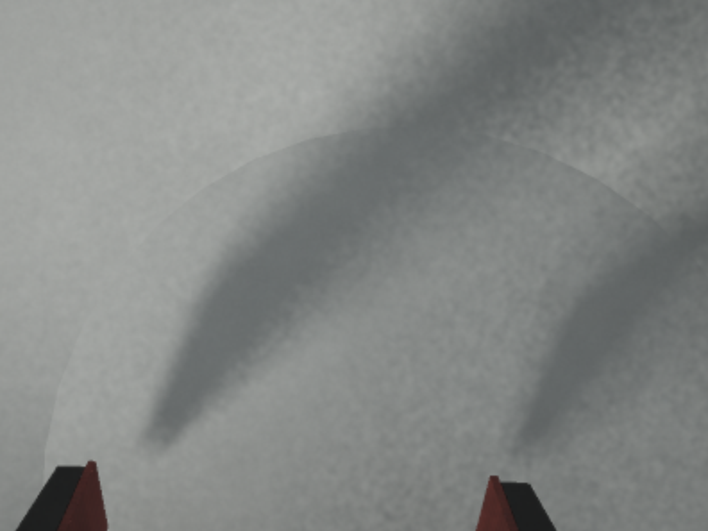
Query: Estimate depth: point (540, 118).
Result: 13 cm
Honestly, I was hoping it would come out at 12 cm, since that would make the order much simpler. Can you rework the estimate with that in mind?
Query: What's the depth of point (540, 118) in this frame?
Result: 13 cm
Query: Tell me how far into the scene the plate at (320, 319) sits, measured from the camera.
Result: 12 cm
